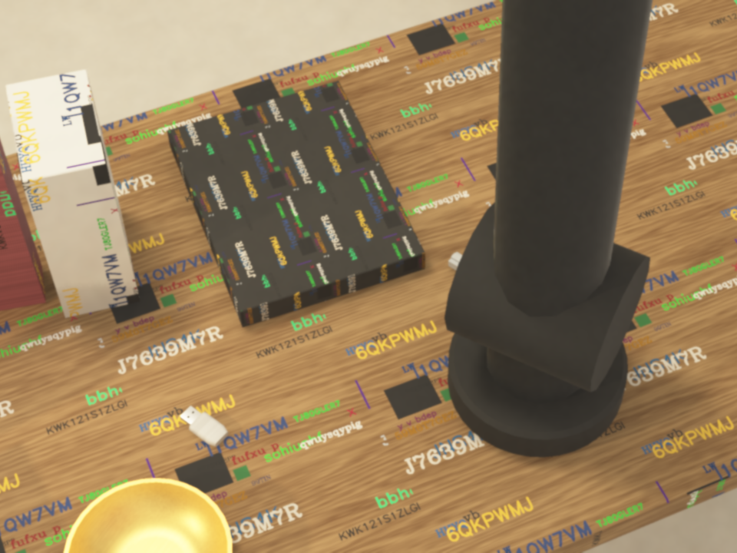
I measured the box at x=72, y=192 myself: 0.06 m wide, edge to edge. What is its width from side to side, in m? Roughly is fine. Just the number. 0.06
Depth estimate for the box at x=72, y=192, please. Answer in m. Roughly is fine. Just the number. 1.05
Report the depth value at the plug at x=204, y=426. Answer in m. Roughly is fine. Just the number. 1.09
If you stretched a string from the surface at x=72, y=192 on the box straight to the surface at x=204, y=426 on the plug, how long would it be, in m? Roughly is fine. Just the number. 0.19
